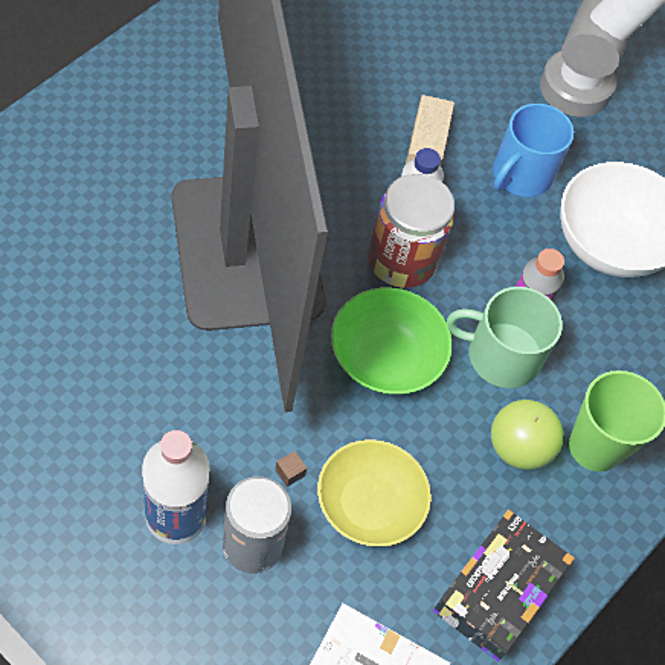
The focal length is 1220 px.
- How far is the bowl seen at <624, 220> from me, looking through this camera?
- 1.55 m
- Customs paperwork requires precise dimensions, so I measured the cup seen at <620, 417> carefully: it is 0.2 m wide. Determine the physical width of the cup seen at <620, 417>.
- 0.2 m
